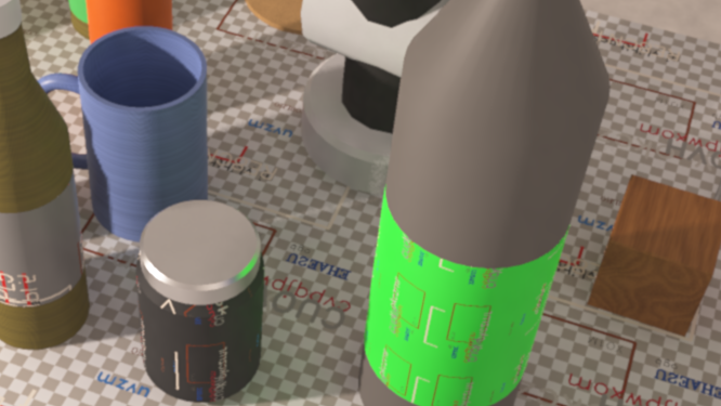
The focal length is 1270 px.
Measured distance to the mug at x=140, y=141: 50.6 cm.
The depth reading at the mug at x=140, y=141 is 50.6 cm.
